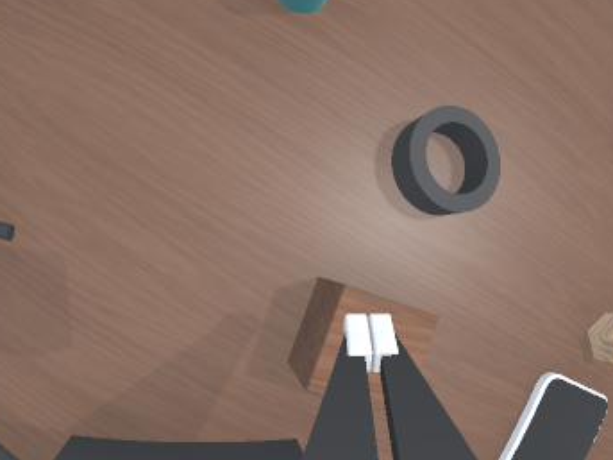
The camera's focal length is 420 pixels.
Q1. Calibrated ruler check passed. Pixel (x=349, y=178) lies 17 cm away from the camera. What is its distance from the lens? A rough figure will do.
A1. 17 cm

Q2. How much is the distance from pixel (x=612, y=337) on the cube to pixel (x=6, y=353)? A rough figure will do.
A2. Roughly 29 cm

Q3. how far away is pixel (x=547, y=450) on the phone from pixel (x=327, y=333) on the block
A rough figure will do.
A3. Roughly 16 cm

